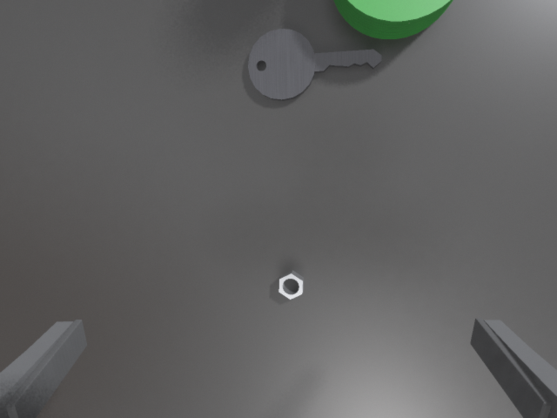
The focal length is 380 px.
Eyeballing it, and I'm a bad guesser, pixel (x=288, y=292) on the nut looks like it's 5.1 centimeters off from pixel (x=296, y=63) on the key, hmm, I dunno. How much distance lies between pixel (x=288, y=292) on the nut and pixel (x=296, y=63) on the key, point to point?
9.2 centimeters.
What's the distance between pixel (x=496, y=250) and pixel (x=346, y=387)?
8.4 centimeters.
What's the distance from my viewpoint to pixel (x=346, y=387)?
16.2 centimeters.
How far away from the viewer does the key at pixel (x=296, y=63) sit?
14.5 centimeters.
